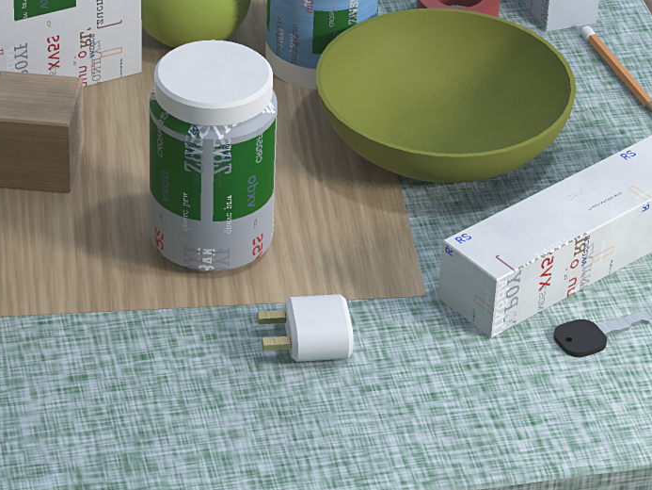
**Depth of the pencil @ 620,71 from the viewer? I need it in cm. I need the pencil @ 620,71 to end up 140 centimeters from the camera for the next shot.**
165 centimeters

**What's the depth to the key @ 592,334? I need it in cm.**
145 centimeters

